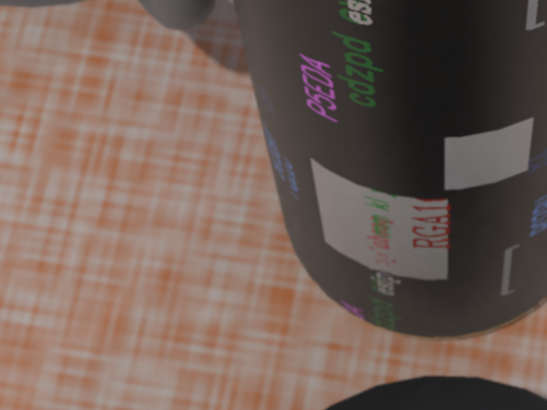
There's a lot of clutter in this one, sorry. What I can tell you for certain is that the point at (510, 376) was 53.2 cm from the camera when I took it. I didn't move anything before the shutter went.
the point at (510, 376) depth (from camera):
53.2 cm.
